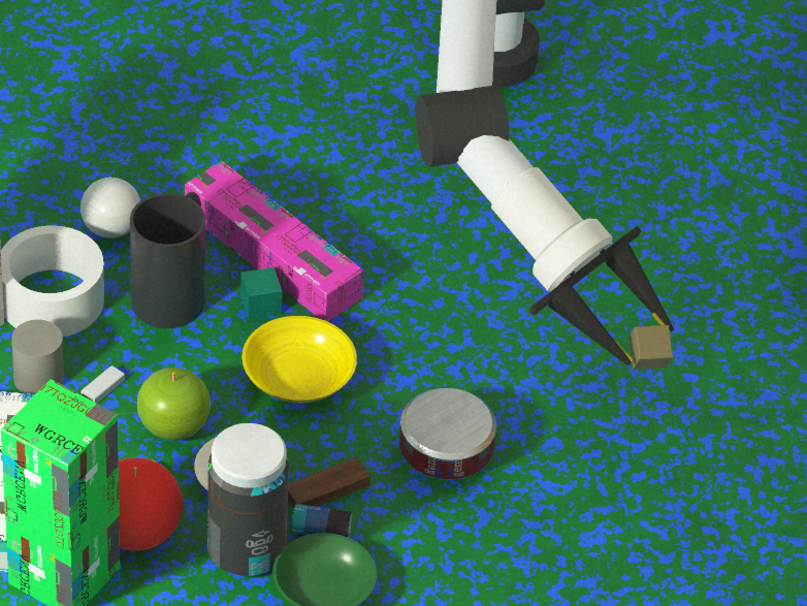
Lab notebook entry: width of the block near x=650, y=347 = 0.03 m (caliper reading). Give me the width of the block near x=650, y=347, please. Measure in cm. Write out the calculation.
Physical span ~ 3.0 cm (given)
Answer: 3.0 cm
